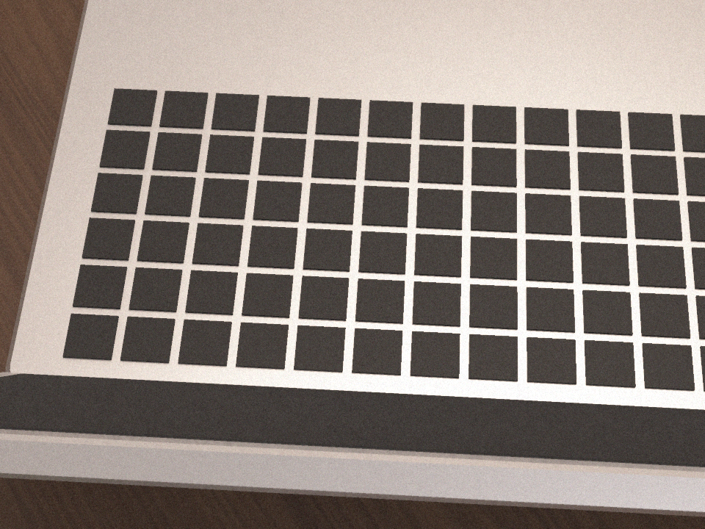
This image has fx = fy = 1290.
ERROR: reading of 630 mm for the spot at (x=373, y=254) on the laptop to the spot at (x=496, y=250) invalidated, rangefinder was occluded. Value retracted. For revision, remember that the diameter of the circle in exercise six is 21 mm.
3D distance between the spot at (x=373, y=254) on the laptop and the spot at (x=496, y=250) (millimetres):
42
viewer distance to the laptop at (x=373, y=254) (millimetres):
443
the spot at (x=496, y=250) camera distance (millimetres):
443
